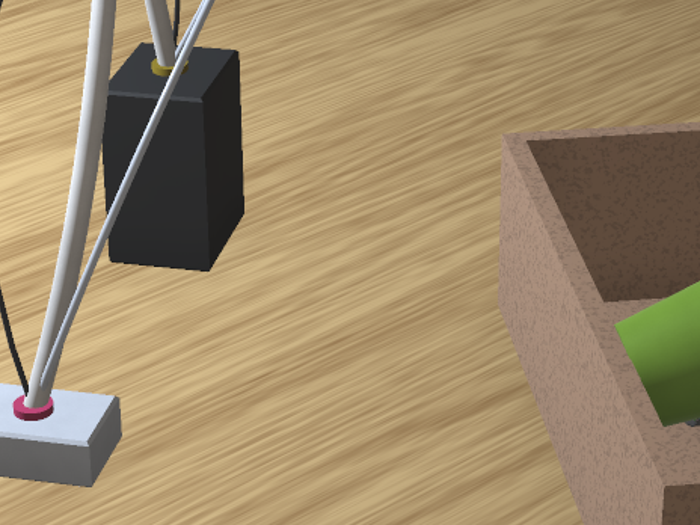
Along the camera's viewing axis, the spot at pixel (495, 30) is 6.1 ft out.
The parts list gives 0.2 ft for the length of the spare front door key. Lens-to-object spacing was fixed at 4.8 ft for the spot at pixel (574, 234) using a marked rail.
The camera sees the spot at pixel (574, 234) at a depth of 4.8 ft.
